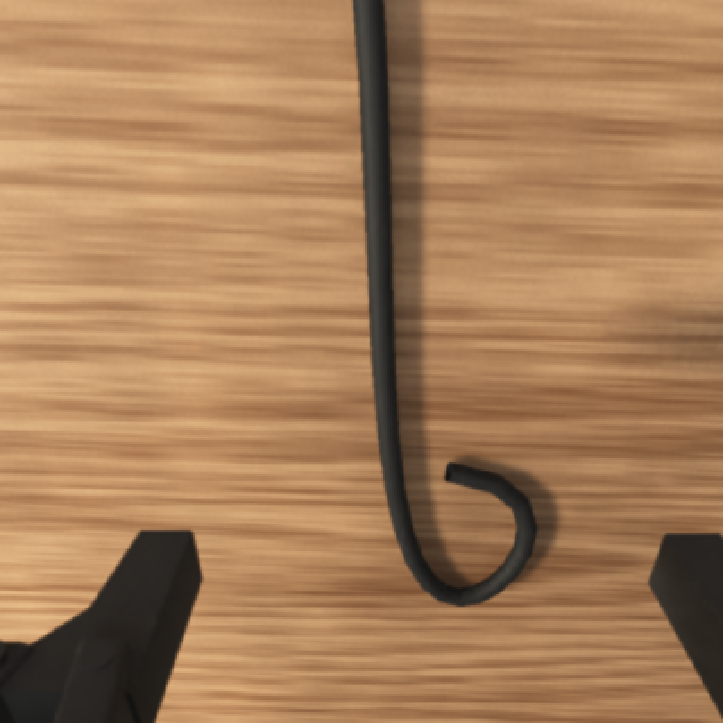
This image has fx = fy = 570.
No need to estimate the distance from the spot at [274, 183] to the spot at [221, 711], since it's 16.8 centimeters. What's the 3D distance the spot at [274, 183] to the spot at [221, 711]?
16.8 centimeters.

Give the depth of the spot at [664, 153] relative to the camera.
10.7 centimeters.

